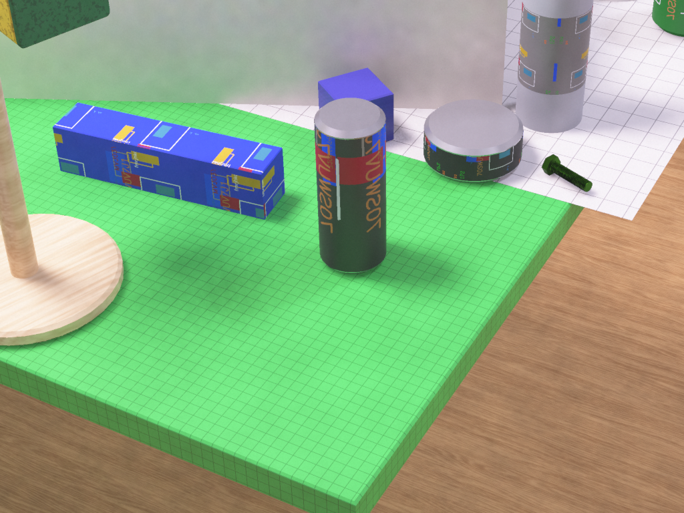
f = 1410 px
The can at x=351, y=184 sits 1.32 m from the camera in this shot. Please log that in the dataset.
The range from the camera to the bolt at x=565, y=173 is 1.5 m.
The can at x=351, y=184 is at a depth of 1.32 m.
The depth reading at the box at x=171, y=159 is 1.47 m.
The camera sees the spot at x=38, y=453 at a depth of 2.81 m.
